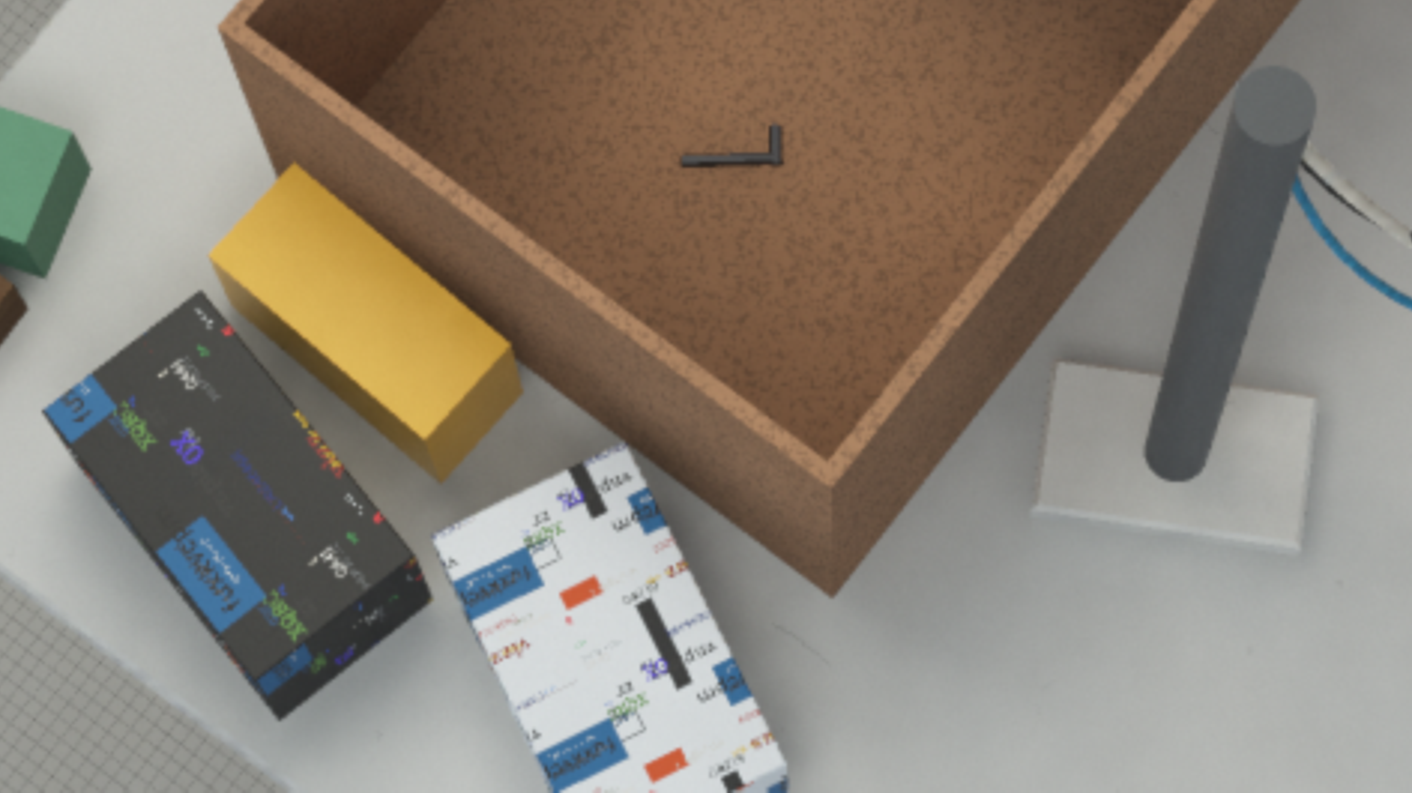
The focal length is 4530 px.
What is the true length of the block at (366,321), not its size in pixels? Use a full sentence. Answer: Along its longest axis, the block at (366,321) measures 0.12 metres.
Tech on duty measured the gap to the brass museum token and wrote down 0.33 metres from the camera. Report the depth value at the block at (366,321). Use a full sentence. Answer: Along the camera's viewing axis, the block at (366,321) is 1.59 metres out.
